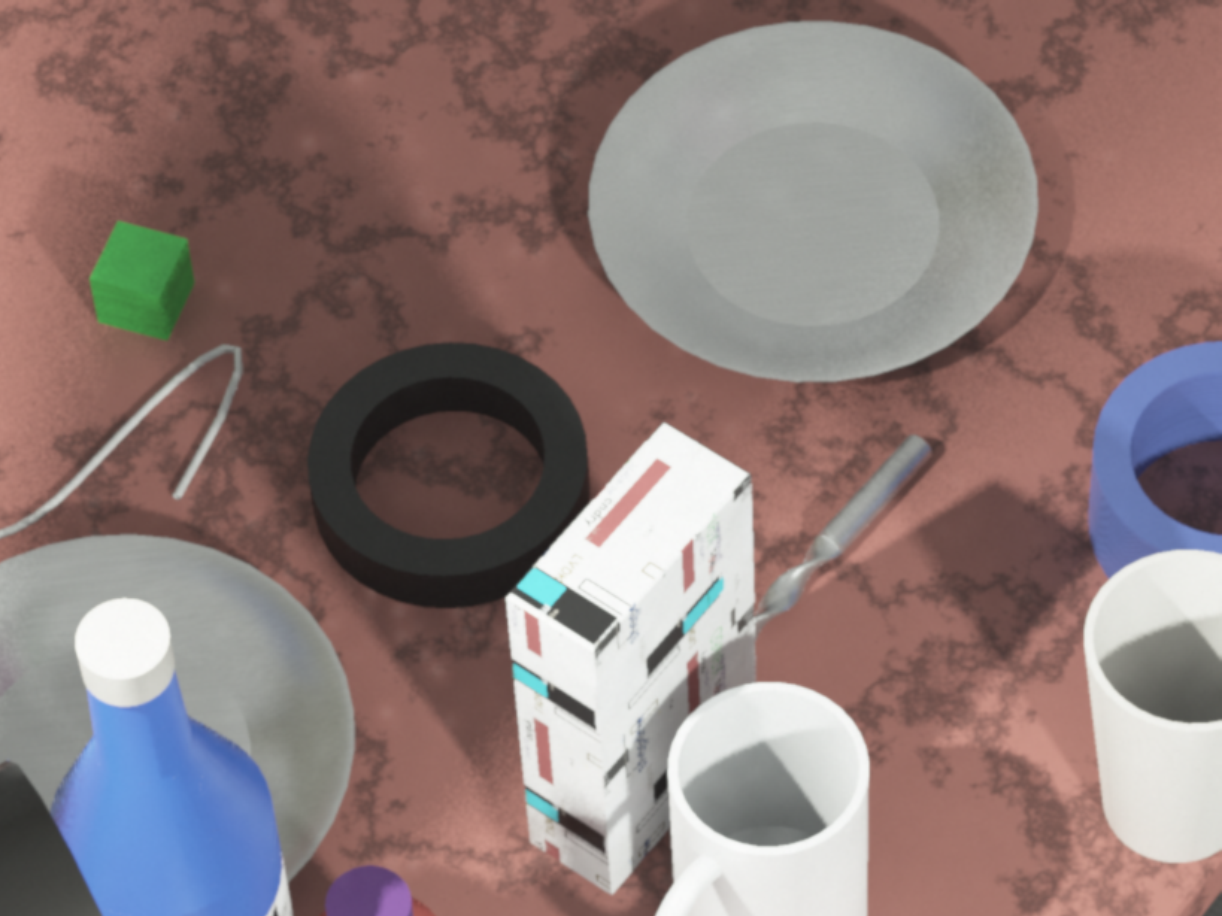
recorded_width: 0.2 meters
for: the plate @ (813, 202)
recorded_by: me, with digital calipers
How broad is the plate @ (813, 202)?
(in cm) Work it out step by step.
Physical size: about 20.0 cm (as stated)
So the width is 20.0 cm.
